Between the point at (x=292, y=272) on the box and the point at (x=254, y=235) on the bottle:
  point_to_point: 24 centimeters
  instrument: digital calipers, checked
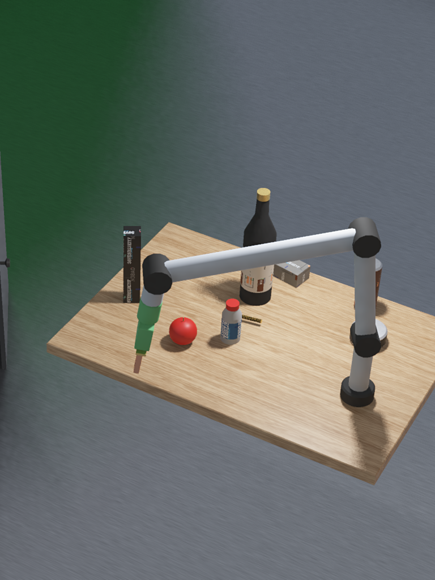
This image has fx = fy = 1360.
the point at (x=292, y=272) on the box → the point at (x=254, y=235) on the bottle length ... 24 centimeters
